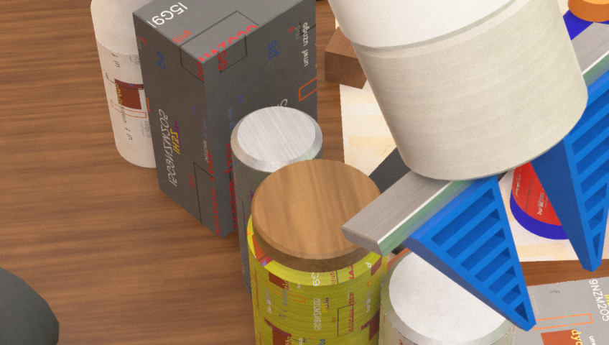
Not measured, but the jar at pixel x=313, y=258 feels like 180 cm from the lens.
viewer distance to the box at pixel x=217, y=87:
73.6 cm.
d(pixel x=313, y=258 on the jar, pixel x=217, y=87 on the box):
15.2 cm.
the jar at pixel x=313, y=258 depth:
63.2 cm.
